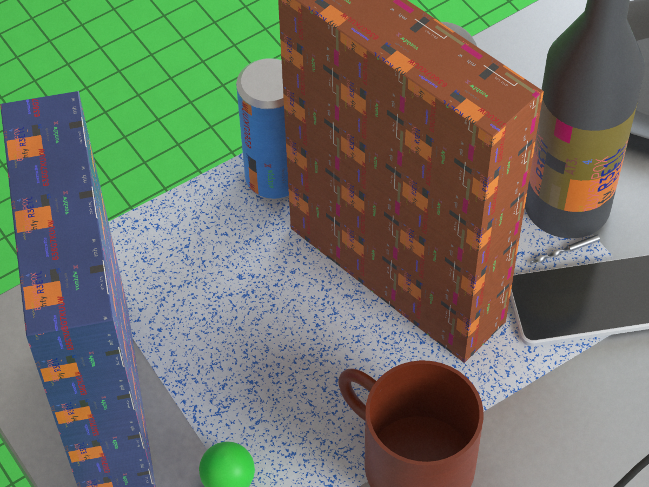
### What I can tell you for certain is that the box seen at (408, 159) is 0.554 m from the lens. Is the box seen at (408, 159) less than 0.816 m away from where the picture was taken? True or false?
true

